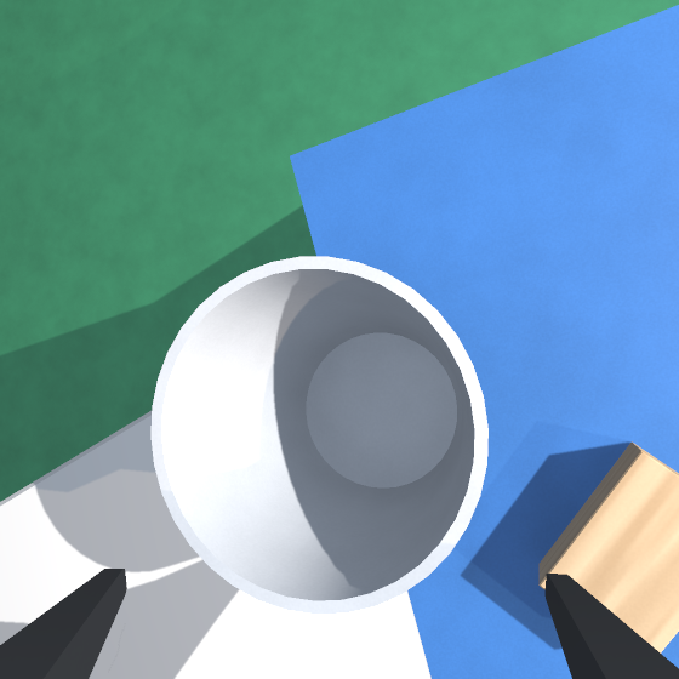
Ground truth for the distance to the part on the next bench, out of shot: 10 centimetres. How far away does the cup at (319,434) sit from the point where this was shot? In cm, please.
23.8
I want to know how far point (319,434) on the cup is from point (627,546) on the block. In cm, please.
10.2
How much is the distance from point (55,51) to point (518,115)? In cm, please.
133.8
